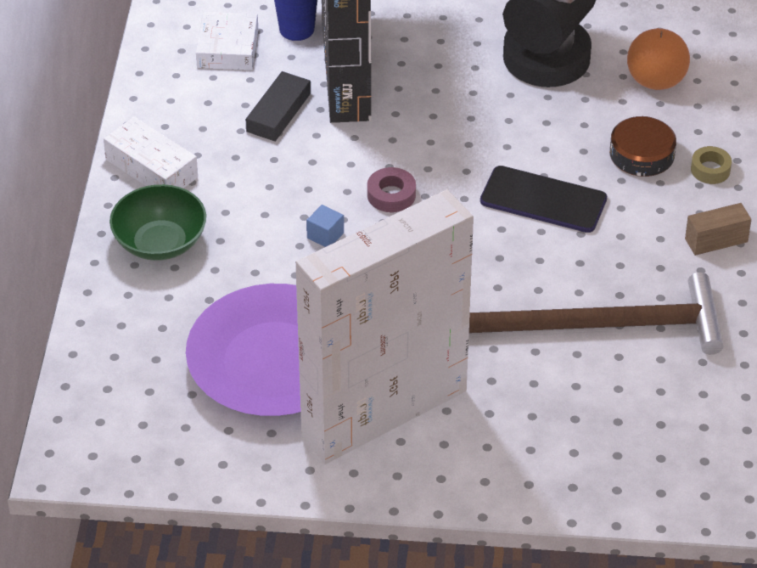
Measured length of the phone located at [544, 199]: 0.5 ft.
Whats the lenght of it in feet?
0.5 ft

